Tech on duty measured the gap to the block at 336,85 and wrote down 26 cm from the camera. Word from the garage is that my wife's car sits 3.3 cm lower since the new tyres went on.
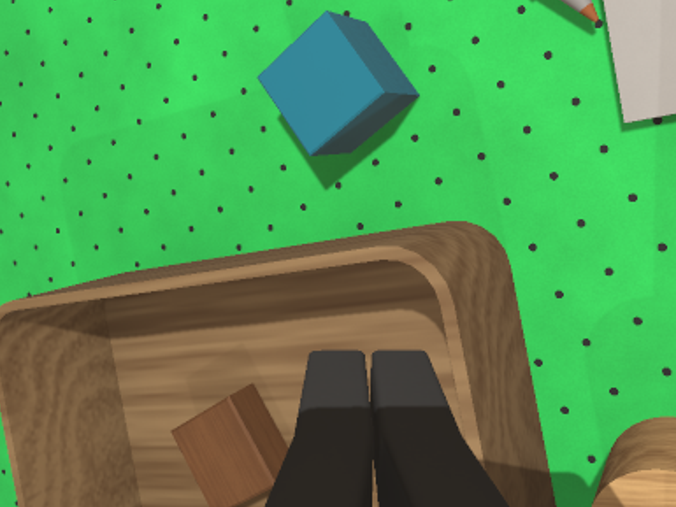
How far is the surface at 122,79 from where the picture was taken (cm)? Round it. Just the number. 35
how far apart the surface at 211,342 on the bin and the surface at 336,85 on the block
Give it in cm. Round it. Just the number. 14
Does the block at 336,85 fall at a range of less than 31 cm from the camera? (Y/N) Y
